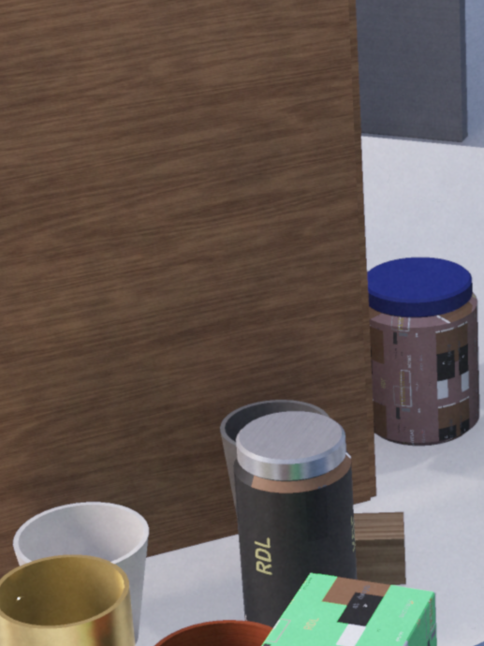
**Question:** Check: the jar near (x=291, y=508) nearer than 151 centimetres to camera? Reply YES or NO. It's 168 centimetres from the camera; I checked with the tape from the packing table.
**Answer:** NO

